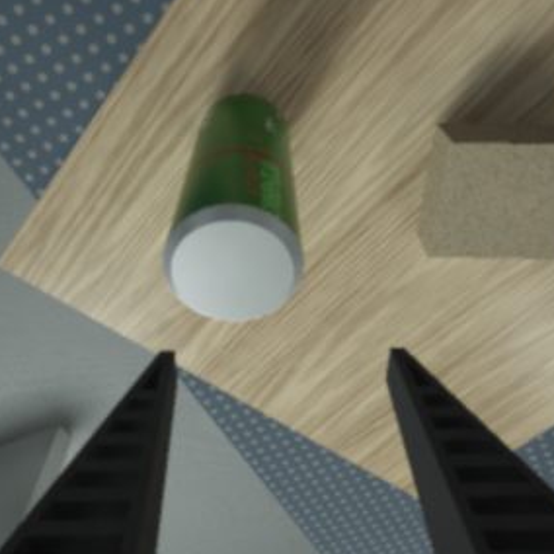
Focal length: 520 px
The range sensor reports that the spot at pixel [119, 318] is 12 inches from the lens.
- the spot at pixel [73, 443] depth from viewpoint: 55.7 inches
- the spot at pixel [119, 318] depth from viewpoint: 12 inches
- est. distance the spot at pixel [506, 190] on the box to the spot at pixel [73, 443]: 55.7 inches
